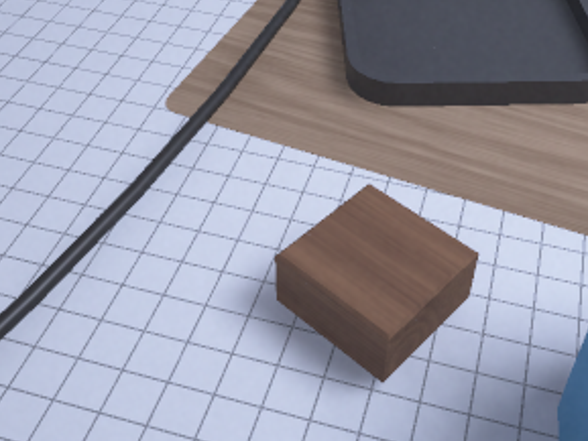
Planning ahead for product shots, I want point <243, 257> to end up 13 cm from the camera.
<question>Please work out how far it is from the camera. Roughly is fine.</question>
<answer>29 cm</answer>
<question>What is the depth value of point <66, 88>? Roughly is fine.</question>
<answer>35 cm</answer>
